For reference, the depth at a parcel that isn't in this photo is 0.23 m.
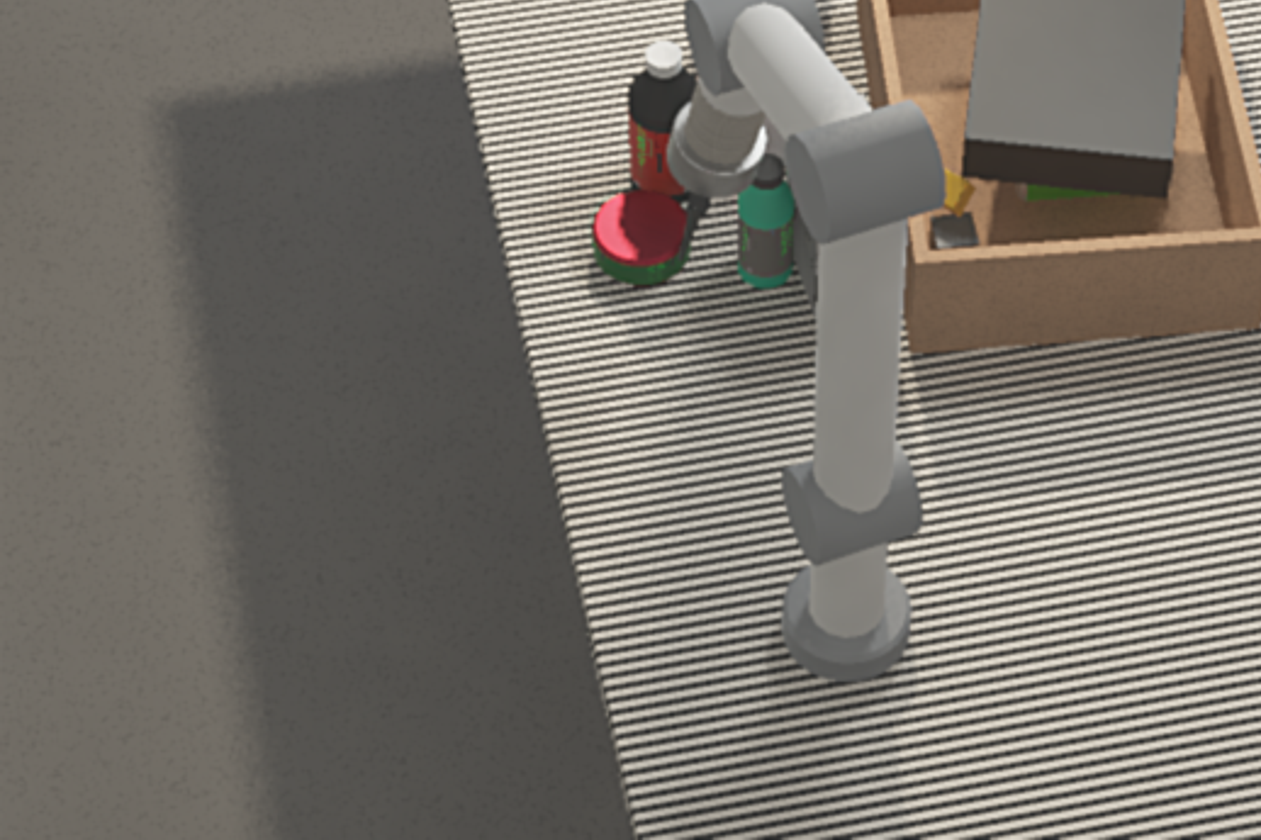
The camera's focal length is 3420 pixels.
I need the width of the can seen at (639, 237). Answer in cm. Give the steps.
Depth ≈ 291.1 cm
Edge pixels: (592, 244), (683, 232)
Apparent span = √((683 - 592)² + (244 - 232)²) = 92 px
True span = depth · apparent span / focal length = 291.1 · 92 / 3420 = 7.8 cm
